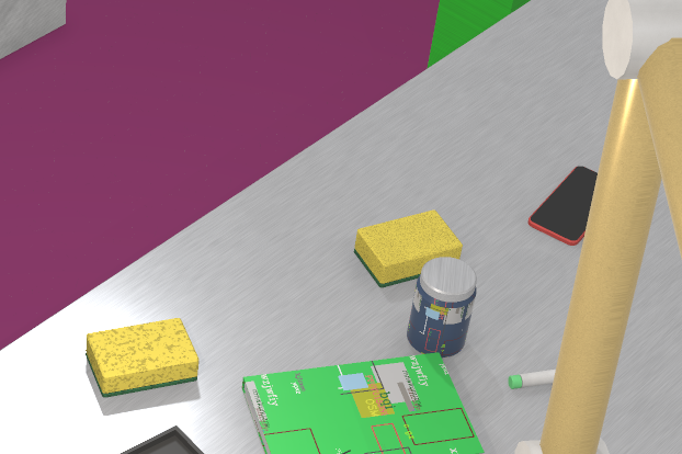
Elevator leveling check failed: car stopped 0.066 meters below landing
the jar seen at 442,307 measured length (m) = 0.11
